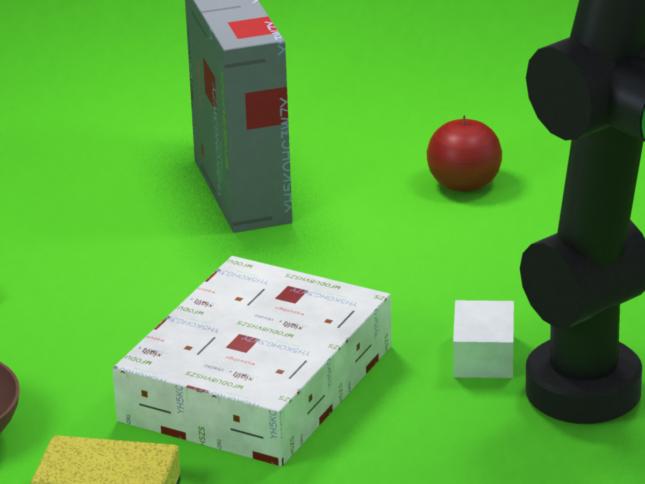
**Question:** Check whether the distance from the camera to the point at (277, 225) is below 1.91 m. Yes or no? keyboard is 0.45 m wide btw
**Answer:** No

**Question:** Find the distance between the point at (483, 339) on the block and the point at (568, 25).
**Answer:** 0.77 m

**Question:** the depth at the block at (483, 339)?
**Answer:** 2.41 m

